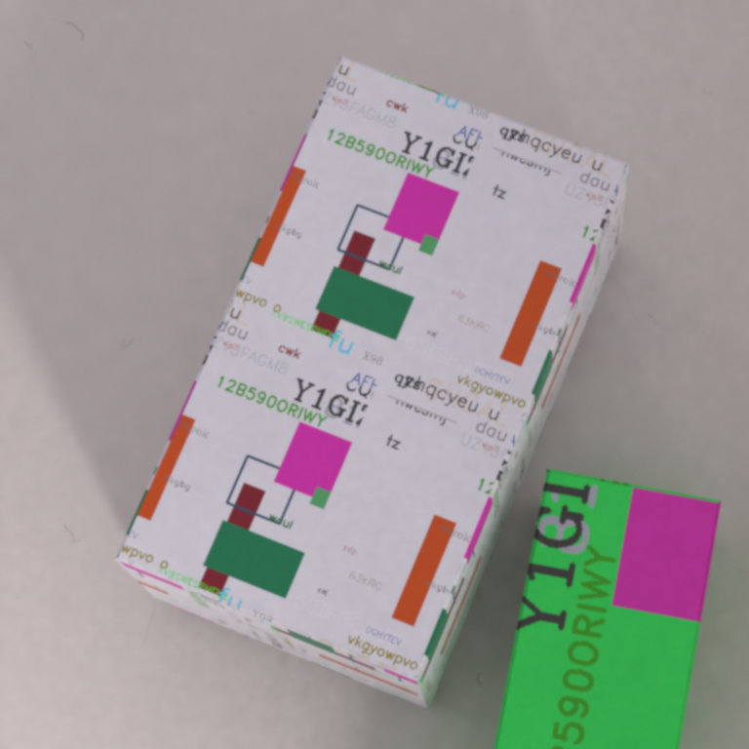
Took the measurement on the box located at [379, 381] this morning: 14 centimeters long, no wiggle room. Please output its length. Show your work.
Actual span: about 14.0 cm (as stated)
There's nothing to calculate: the length is 14.0 cm.
